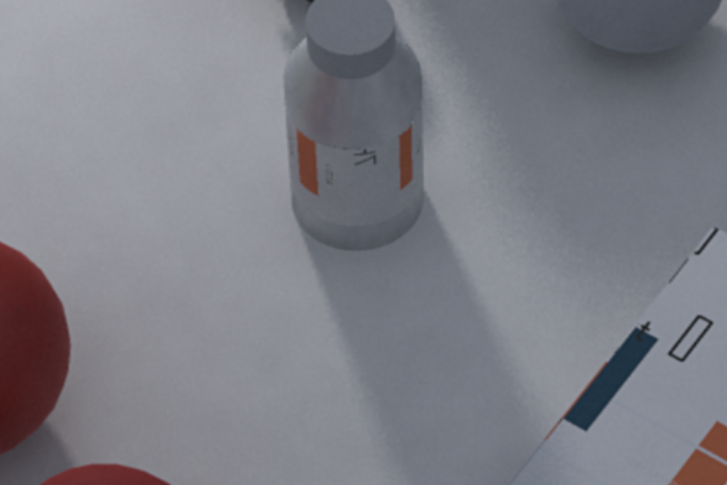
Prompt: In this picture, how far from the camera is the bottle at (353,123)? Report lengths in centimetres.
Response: 118.2 centimetres

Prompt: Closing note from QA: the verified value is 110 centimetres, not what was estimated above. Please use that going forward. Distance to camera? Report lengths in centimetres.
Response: 110 centimetres

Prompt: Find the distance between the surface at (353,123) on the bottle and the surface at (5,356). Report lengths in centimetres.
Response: 13.3 centimetres

